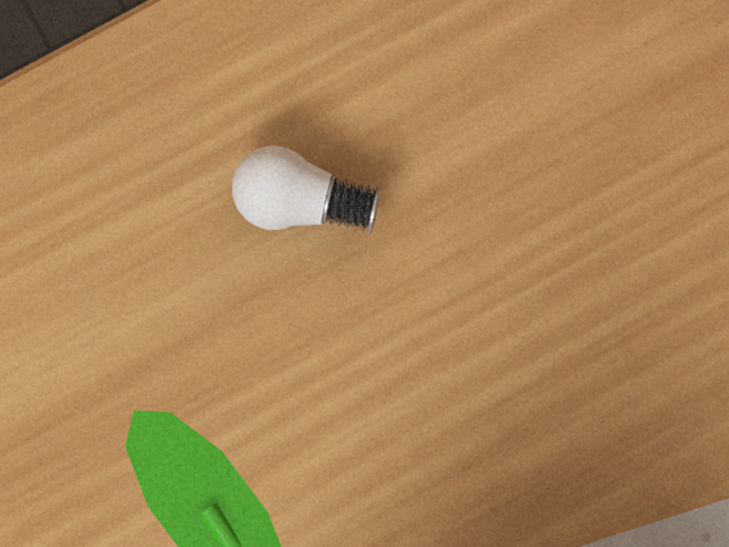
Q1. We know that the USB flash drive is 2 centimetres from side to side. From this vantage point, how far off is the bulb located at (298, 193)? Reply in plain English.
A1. About 78 centimetres.

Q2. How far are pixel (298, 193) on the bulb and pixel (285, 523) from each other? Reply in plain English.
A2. Close to 8 centimetres.

